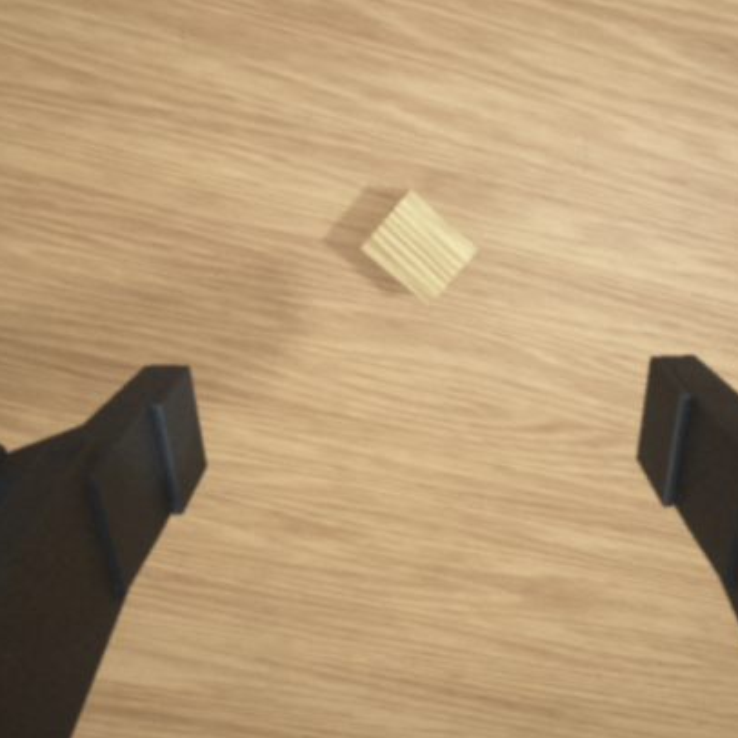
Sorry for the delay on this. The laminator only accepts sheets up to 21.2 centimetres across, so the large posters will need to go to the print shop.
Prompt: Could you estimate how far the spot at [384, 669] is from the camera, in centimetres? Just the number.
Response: 29.7

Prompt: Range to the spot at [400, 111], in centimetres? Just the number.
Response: 22.7

